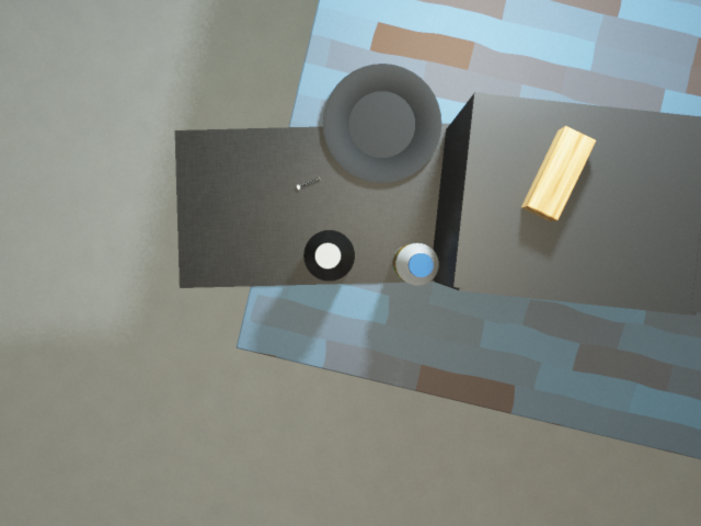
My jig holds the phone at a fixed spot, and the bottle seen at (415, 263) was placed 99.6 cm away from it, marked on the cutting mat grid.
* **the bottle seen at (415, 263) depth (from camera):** 99.6 cm.
